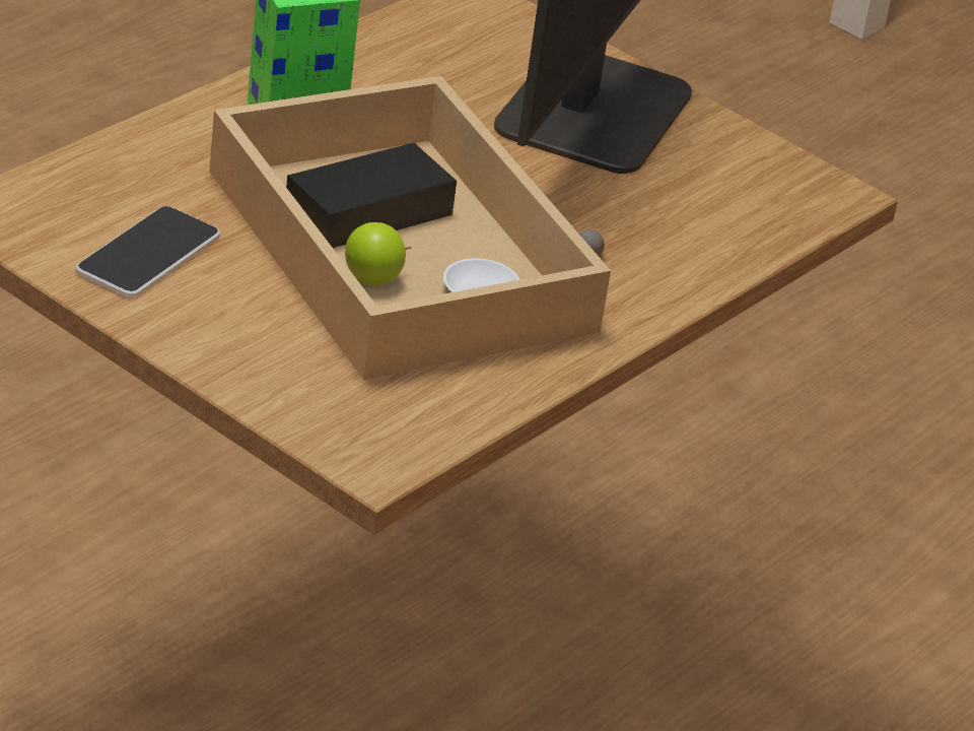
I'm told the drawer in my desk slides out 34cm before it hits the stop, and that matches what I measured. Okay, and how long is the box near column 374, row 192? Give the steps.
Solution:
Depth ≈ 311.9 cm
Edge pixels: (305, 212), (450, 174)
Span in the image = √((450 − 305)² + (212 − 174)²) = 150 px
Focal length ≈ 3060 px
Physical span = depth × span in the image ÷ focal length = 311.9 × 150 ÷ 3060 = 15.3 cm
